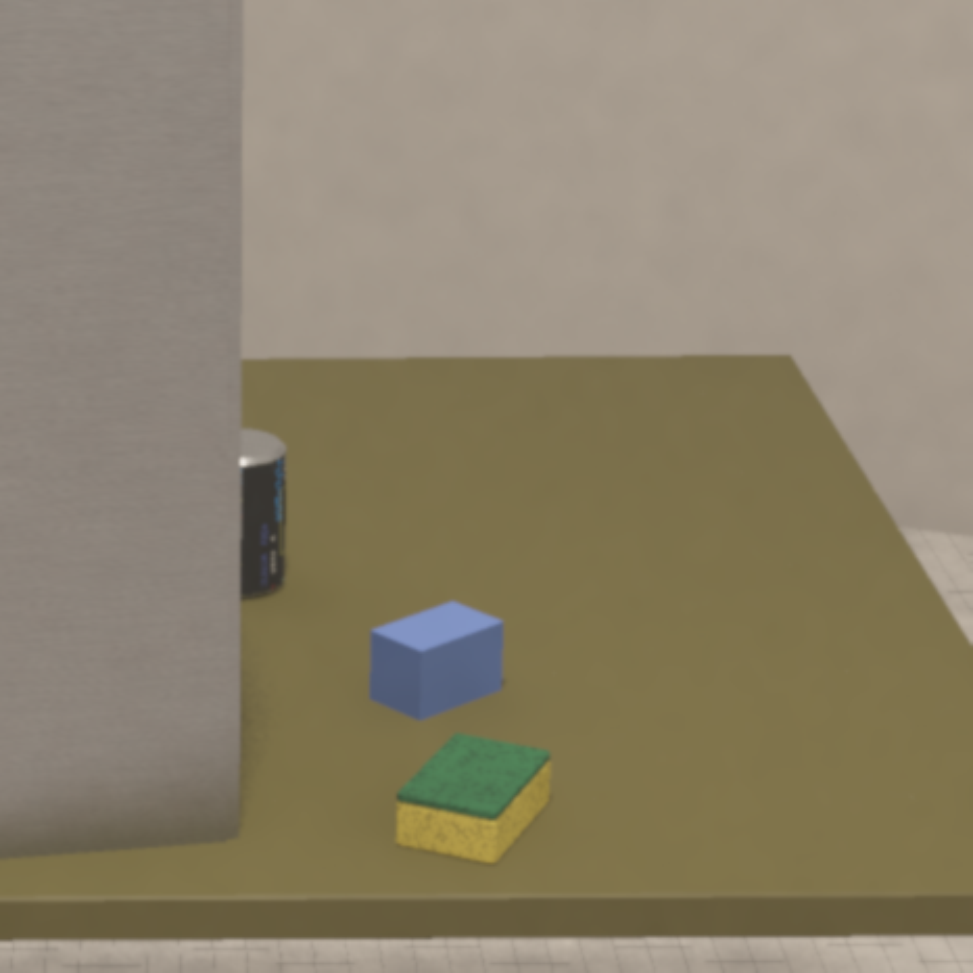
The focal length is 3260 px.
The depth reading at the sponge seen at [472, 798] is 6.5 ft.
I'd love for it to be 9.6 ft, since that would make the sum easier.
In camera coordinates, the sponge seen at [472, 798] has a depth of 6.5 ft.
